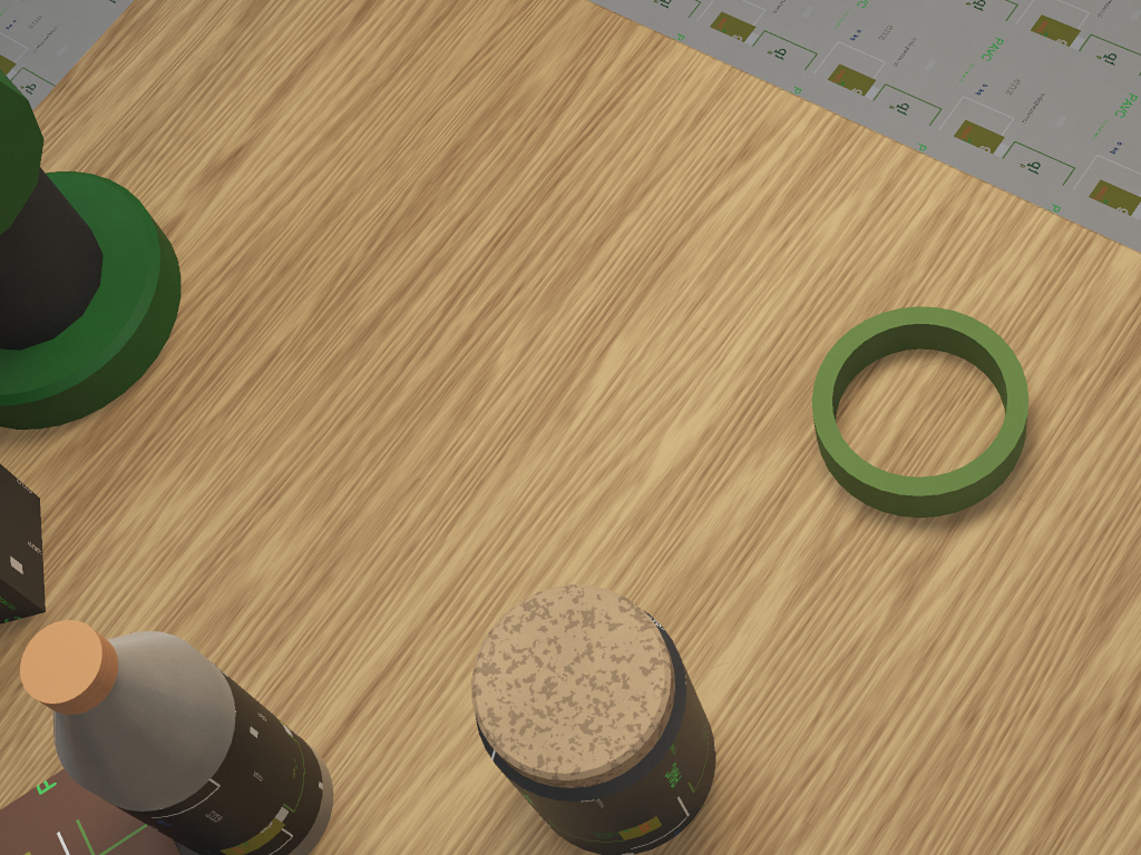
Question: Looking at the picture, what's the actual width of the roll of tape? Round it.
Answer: Approx. 9 centimetres.

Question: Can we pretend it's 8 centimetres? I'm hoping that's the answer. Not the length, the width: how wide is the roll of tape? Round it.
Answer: Approx. 9 centimetres.

